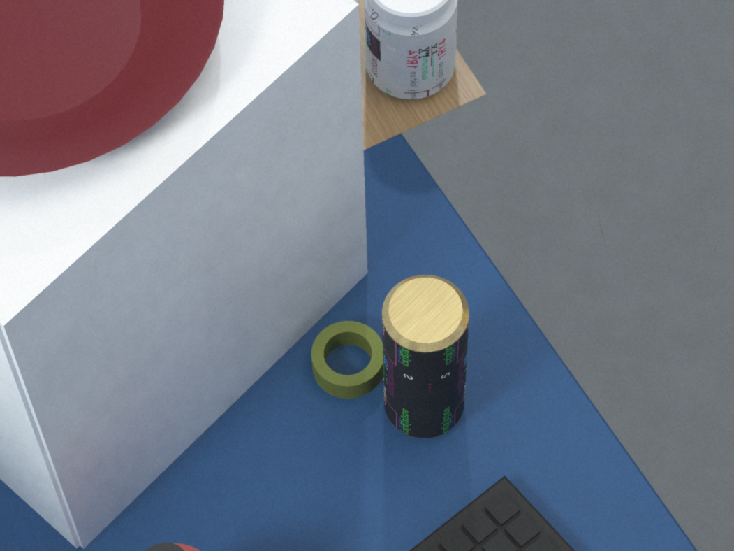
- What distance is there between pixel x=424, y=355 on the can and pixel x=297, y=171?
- Approximately 0.14 metres.
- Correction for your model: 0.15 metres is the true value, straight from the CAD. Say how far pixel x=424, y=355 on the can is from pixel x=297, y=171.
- 0.15 metres.
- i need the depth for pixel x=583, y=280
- Approximately 2.56 metres.
